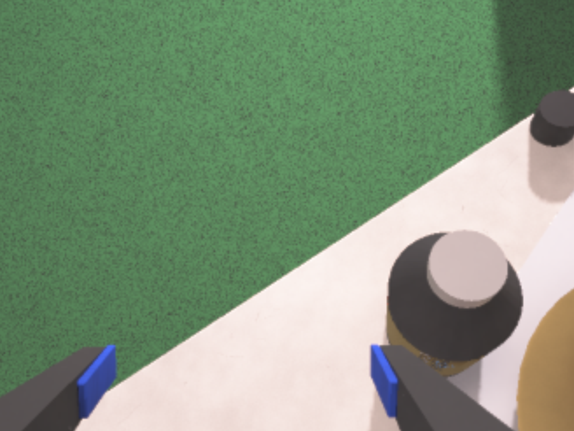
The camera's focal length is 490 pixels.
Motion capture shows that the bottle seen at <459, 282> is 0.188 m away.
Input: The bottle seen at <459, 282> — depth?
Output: 0.188 m
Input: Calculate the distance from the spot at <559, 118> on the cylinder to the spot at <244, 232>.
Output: 0.818 m
